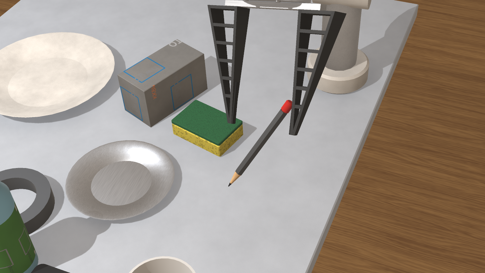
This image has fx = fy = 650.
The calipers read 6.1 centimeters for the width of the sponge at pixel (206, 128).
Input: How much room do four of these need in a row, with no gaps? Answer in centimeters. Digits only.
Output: 24.4
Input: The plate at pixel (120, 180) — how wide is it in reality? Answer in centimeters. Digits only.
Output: 14.3
